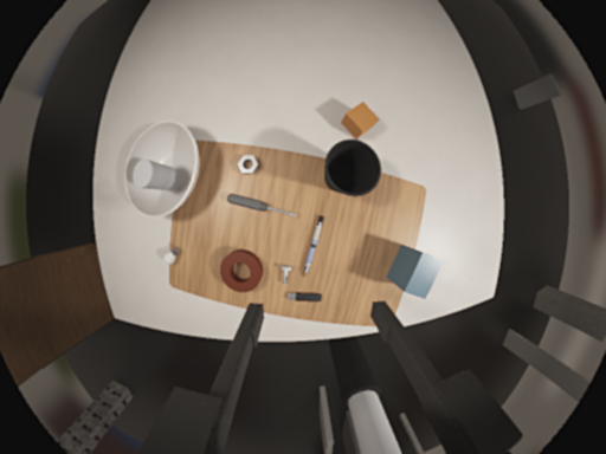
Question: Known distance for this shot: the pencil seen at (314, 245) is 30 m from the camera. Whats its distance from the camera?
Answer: It looks closer to 29.6 centimetres, so I'd double-check that 30 m.

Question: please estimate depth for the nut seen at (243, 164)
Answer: Somewhere near 28.1 centimetres.

